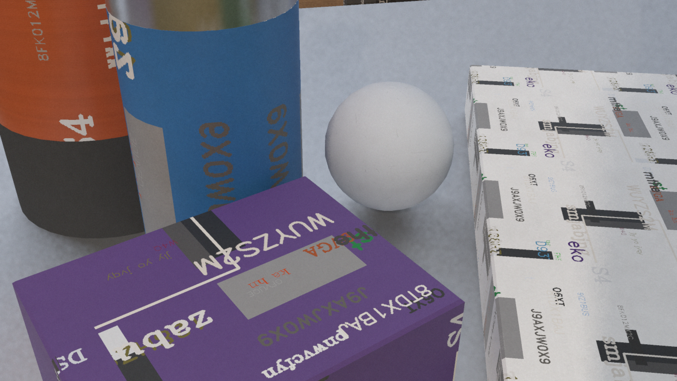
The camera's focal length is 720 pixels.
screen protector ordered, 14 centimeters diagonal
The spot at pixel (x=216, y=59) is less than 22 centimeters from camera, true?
yes

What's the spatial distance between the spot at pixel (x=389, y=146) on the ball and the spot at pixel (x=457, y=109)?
11.3 centimeters

